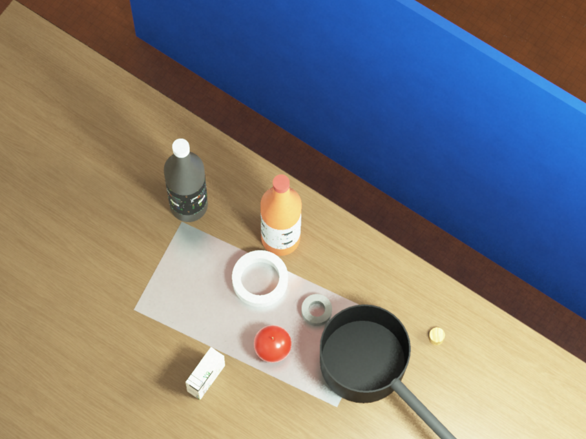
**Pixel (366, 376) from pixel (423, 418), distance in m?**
0.18

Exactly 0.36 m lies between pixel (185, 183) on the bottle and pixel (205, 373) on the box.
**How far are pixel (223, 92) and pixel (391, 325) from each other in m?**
1.24

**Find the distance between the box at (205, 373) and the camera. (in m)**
3.18

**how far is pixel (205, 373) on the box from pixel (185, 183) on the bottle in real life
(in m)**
0.36

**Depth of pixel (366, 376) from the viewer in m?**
3.25

